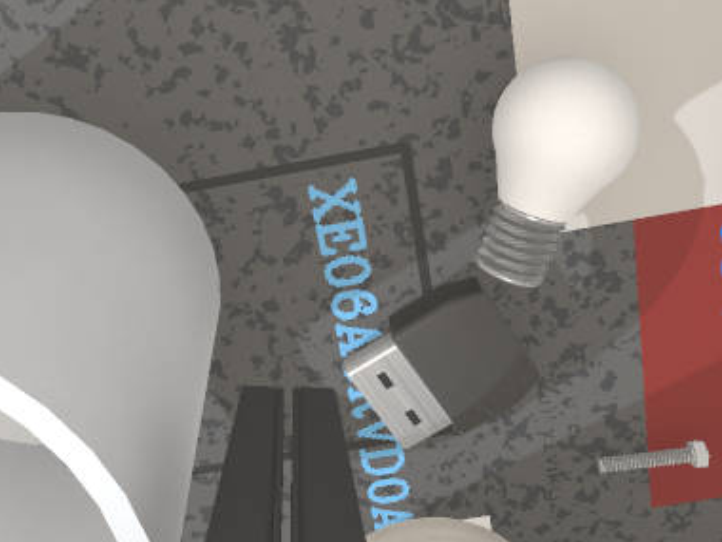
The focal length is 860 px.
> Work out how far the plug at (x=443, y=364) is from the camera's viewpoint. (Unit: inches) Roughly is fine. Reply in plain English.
6 in.
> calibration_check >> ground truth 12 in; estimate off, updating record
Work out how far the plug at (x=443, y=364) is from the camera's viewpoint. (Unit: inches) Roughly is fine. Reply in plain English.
12 in from the camera.
